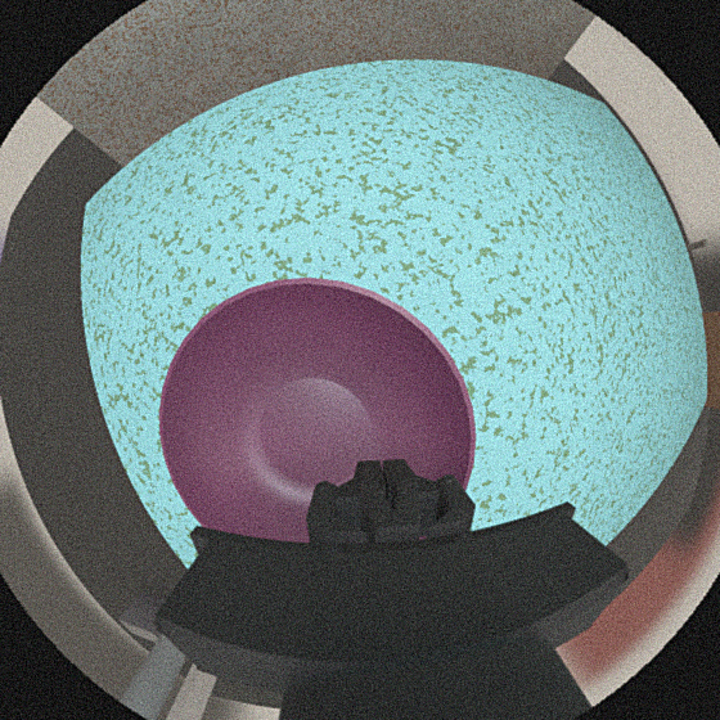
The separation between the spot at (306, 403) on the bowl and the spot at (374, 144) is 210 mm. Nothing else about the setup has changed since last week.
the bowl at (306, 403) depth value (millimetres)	163
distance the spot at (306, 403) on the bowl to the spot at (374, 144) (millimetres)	210
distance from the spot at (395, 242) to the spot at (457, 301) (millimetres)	59
